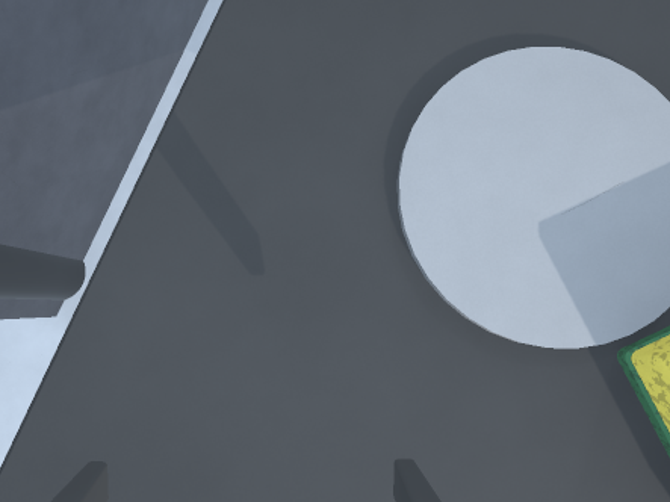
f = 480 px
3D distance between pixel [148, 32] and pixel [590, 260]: 69.1 centimeters
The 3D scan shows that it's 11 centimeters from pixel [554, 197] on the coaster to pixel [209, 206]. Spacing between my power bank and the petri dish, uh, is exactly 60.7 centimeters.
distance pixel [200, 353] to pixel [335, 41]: 11.3 centimeters
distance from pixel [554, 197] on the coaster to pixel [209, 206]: 11 centimeters
